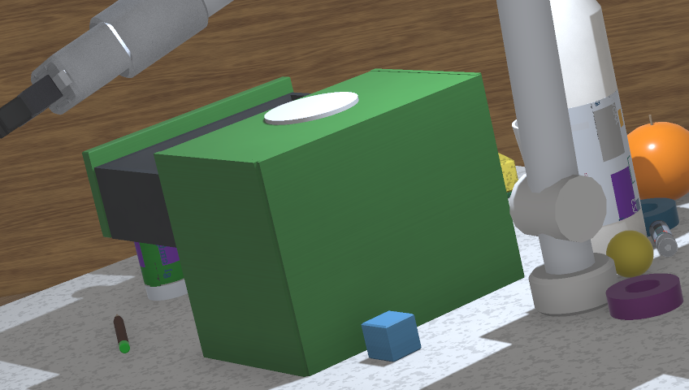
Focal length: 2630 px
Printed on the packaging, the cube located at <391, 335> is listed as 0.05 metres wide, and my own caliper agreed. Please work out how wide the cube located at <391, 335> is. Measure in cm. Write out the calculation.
Actual size ≈ 5.0 cm (from the question)
So the width is 5.0 cm.
